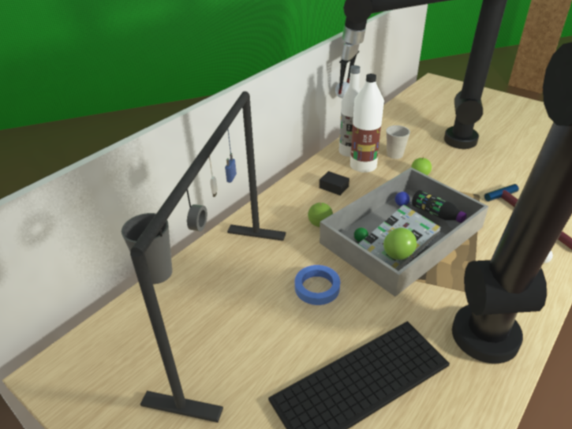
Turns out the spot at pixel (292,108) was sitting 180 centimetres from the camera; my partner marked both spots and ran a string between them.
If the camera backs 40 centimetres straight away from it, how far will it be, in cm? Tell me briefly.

That comes to 220 centimetres.

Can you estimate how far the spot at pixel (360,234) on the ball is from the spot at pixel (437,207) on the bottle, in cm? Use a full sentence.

Measured point to point, the spot at pixel (437,207) on the bottle and the spot at pixel (360,234) on the ball are 27 centimetres apart.

